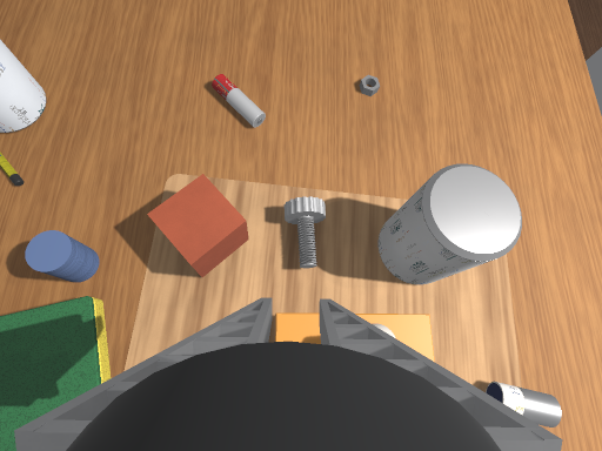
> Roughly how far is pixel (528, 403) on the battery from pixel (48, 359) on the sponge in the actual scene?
roughly 380 mm
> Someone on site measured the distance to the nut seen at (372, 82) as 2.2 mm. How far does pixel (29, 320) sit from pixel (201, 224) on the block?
150 mm
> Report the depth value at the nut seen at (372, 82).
It looks closer to 408 mm, so I'd double-check that 2.2 mm.
